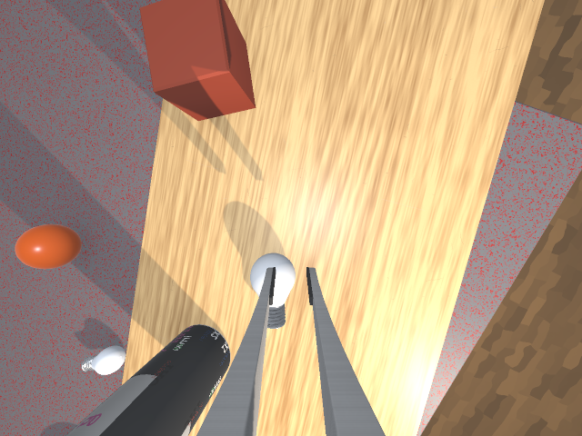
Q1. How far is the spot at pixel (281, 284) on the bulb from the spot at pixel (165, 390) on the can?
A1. ~9.1 cm

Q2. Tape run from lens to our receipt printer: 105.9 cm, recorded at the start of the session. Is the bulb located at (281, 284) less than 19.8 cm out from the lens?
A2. yep

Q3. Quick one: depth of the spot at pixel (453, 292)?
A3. ~16.4 cm

